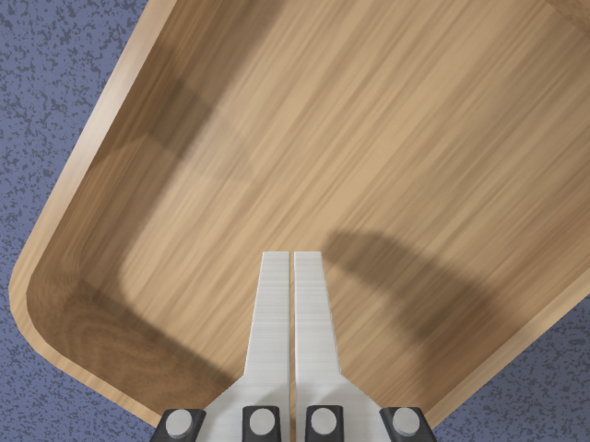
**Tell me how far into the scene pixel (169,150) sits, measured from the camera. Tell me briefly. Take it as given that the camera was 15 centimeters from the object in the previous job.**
12.7 centimeters from the camera.

